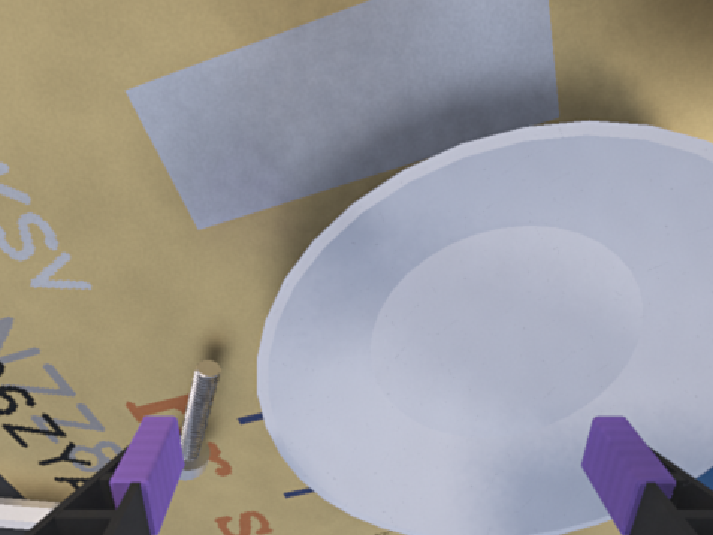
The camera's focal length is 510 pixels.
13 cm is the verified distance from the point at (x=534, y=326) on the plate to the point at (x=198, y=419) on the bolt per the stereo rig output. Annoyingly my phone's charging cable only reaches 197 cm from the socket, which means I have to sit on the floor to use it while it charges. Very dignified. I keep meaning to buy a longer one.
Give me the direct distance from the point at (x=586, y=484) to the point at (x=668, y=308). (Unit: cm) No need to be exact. I get 8 cm.
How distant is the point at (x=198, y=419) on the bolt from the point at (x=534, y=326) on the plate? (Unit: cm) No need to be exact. Straight line: 13 cm.
